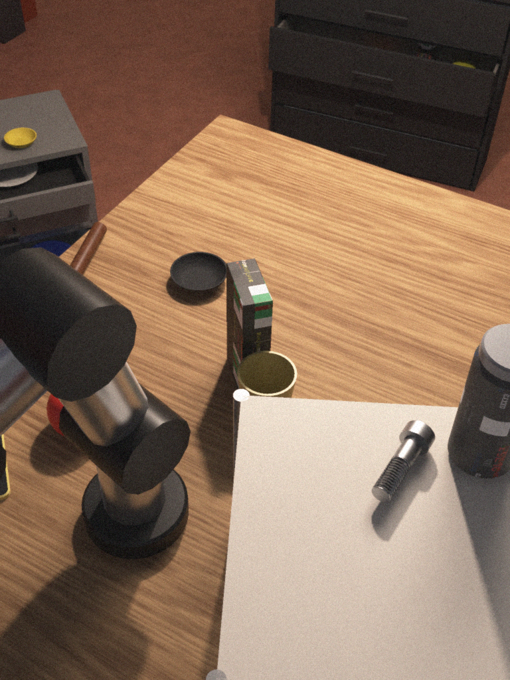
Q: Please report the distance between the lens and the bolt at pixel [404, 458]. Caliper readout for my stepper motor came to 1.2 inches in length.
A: Measured from the camera, the bolt at pixel [404, 458] is 31.7 inches away.
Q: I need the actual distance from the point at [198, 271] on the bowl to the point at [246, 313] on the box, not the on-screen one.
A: The point at [198, 271] on the bowl and the point at [246, 313] on the box are 12.8 inches apart.
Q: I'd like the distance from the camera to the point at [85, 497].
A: Relative to the camera, the point at [85, 497] sits at a depth of 41.5 inches.
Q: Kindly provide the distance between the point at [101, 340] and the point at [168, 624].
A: Taking depth into account, the point at [101, 340] and the point at [168, 624] are 15.6 inches apart.
